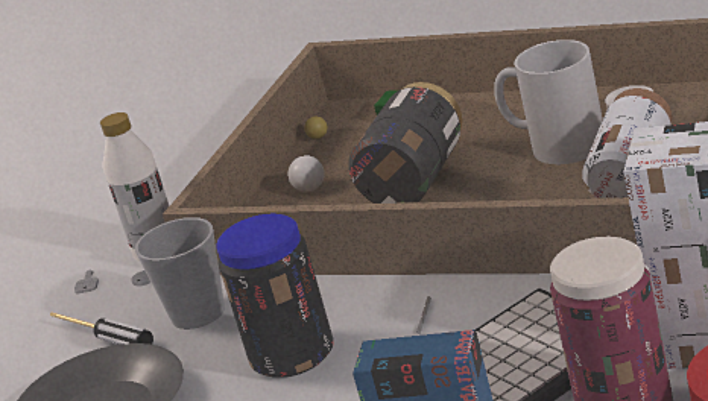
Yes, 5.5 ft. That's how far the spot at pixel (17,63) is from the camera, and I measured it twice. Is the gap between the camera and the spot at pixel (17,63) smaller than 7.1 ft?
yes
